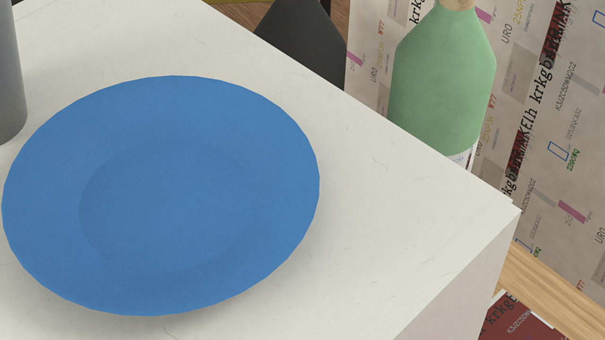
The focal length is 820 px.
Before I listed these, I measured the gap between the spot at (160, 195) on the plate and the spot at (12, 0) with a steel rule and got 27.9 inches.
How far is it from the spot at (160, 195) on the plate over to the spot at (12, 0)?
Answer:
27.9 inches.
